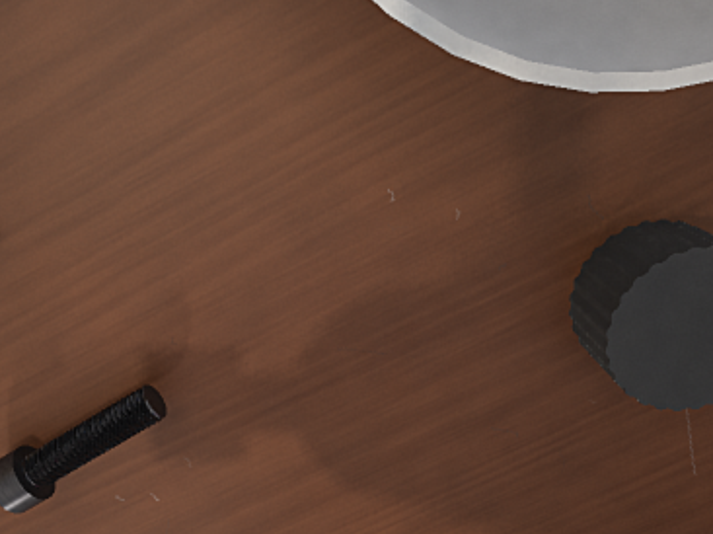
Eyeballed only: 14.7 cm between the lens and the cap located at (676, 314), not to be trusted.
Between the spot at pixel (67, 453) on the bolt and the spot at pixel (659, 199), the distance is 15.9 cm.
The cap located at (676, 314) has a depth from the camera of 16.4 cm.
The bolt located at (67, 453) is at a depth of 17.4 cm.
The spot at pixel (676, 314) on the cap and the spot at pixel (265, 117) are 10.2 cm apart.
